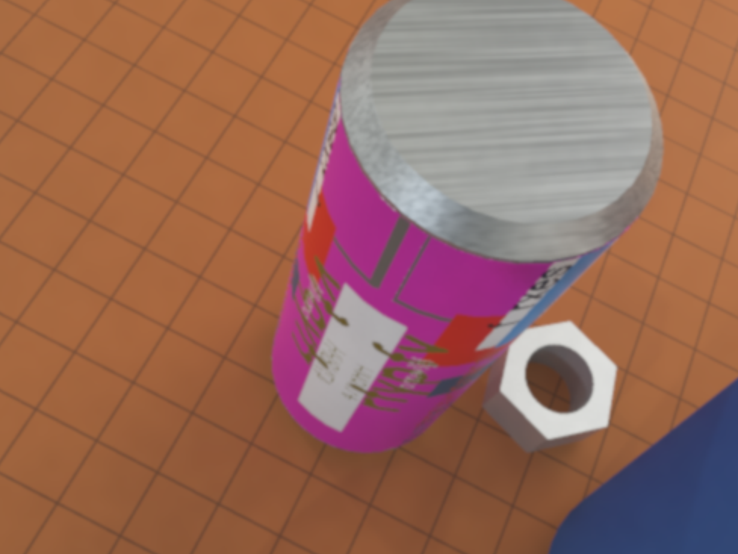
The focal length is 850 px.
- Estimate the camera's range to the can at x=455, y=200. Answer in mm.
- approximately 122 mm
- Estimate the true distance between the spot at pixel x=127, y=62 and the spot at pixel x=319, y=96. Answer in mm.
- approximately 64 mm
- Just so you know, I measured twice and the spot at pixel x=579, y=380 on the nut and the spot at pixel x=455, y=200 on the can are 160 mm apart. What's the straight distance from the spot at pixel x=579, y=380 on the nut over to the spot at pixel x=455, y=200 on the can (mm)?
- 160 mm
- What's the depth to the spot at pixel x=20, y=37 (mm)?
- approximately 300 mm
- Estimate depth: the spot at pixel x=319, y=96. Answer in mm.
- approximately 314 mm
